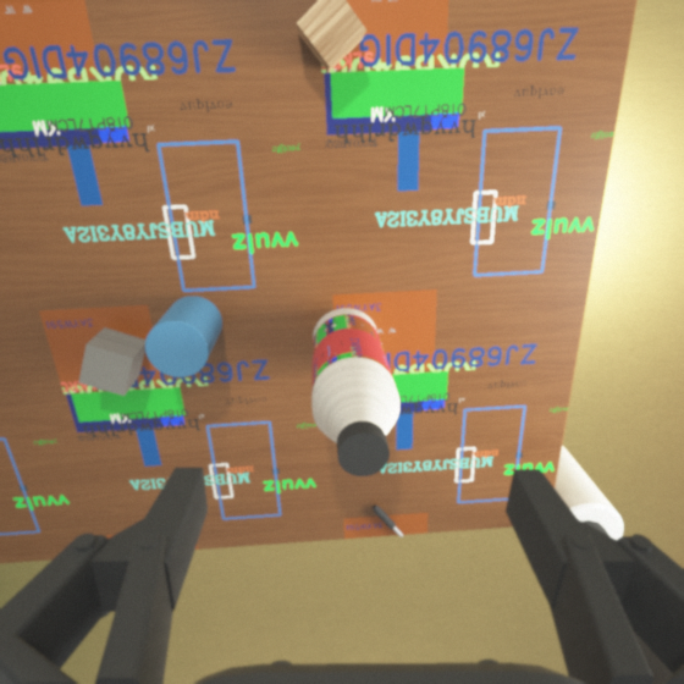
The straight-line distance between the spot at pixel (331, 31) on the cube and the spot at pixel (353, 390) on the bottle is 234mm.
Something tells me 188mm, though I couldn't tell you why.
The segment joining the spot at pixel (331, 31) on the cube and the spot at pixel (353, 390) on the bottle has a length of 234mm.
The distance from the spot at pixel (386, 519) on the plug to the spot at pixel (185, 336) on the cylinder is 294mm.
